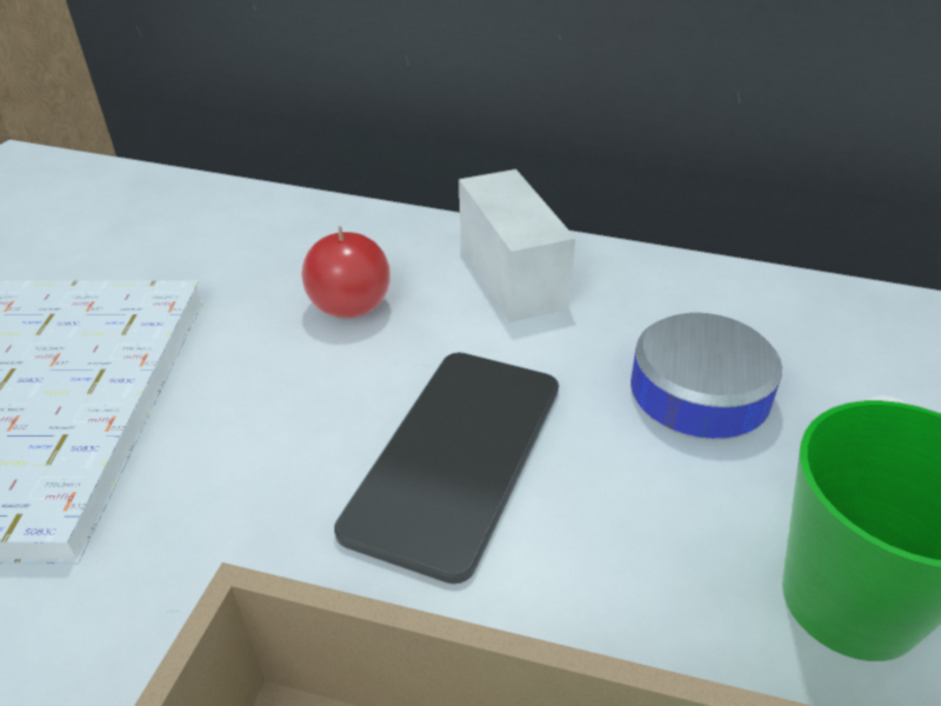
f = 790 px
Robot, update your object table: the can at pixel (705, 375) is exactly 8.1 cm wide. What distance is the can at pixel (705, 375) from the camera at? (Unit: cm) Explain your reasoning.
Real span ≈ 8.1 cm, as given
Edges: (635, 353), (774, 398)
Span in the image = √((774 − 635)² + (398 − 353)²) = 146 px
Depth = focal length × real span ÷ span in the image = 790 × 8.1 ÷ 146 = 43.8 cm
